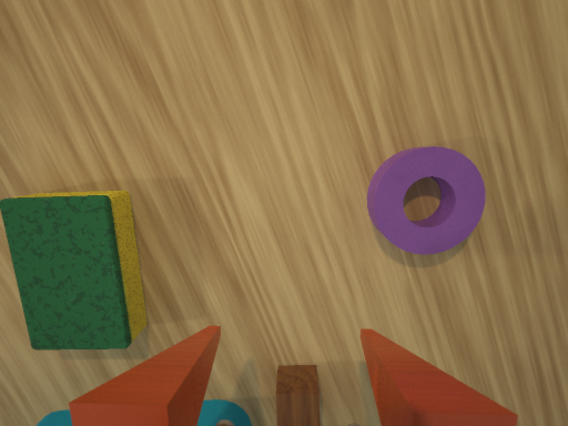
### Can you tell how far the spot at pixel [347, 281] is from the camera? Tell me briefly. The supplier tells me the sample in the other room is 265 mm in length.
Around 218 mm.

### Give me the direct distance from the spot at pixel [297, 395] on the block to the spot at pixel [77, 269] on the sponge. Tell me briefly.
That's roughly 167 mm.

